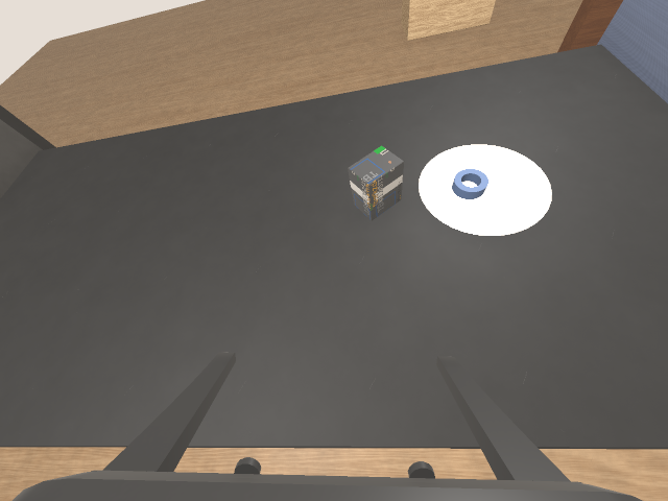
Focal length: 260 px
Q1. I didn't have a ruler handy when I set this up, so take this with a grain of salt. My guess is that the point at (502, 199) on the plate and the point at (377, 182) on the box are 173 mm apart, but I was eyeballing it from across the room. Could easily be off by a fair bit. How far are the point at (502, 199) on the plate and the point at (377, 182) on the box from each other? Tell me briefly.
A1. roughly 225 mm

